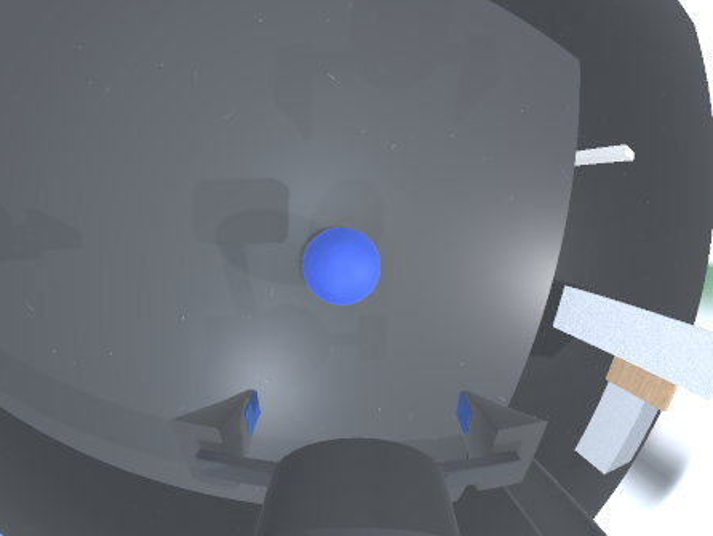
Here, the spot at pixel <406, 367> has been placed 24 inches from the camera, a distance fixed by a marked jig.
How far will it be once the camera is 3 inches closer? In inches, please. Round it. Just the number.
21

